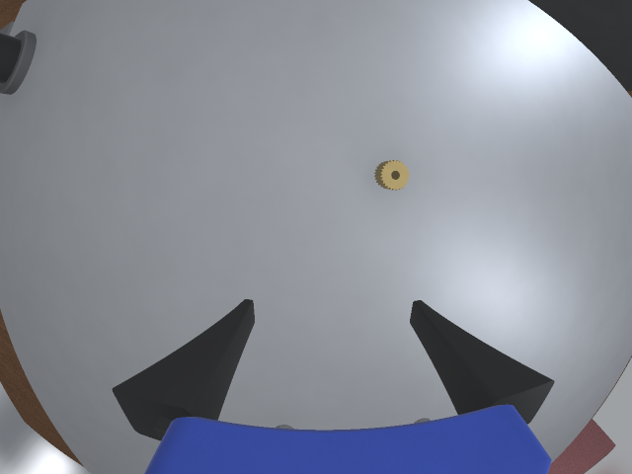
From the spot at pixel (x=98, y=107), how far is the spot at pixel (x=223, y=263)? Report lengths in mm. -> 190 millimeters
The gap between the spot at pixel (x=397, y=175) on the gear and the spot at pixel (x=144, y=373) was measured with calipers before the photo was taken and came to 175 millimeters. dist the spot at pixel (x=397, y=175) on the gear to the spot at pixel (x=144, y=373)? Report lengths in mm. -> 175 millimeters
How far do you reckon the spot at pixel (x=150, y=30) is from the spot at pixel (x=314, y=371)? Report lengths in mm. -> 343 millimeters
